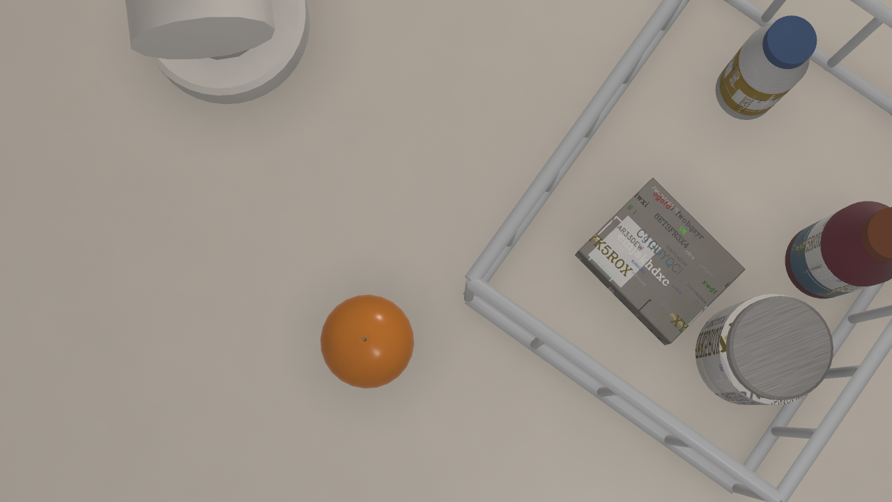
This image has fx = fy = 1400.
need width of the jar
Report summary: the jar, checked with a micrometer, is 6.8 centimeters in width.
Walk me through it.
Real size ≈ 6.8 cm (given)
There's nothing to calculate: the width is 6.8 cm.
